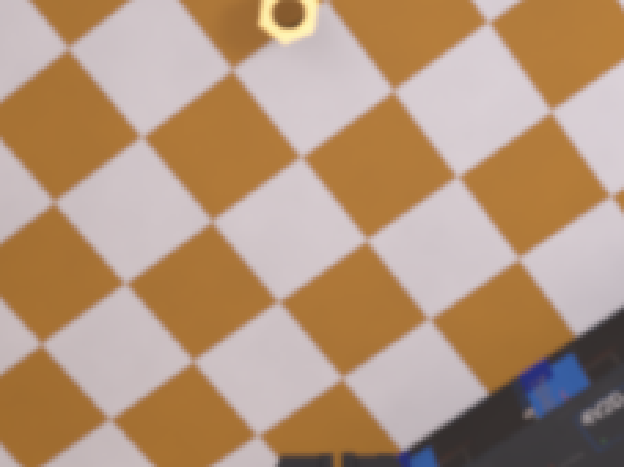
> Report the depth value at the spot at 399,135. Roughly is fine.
0.46 meters.
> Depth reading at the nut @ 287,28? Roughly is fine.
0.44 meters.
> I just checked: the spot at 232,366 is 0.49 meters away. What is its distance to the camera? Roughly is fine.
0.49 meters.
